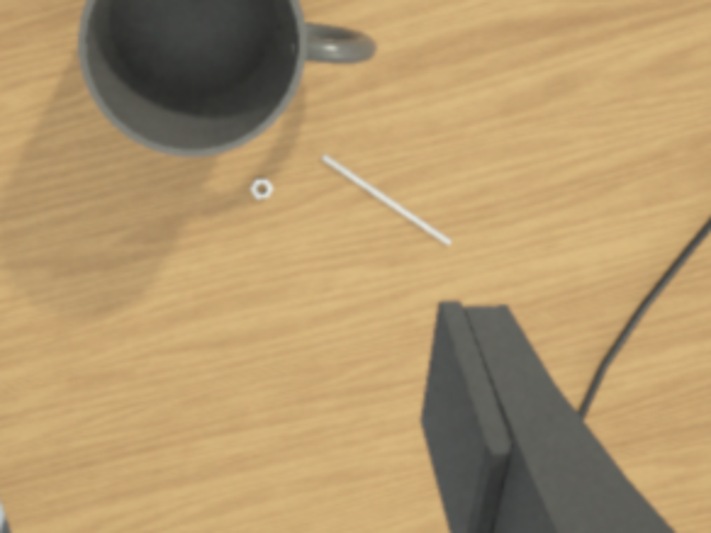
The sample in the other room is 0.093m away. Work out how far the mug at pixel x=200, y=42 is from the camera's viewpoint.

Roughly 0.457m.

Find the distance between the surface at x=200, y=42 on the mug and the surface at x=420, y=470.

The distance is about 0.277m.

